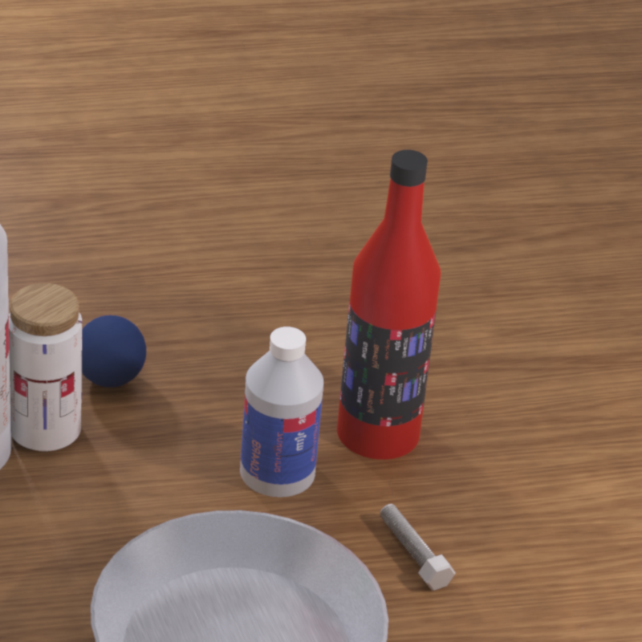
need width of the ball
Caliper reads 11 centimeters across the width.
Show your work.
Actual size = 11.0 cm (from the question)
Answer: 11.0 cm
